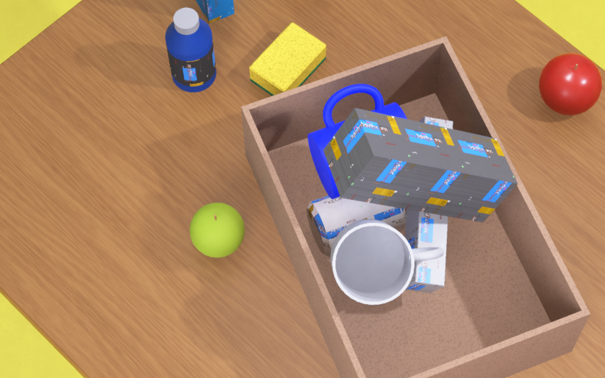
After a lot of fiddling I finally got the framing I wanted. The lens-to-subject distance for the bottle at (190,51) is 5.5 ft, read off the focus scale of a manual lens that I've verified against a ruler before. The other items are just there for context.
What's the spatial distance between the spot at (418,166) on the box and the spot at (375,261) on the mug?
roughly 0.5 ft
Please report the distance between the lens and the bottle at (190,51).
5.5 ft
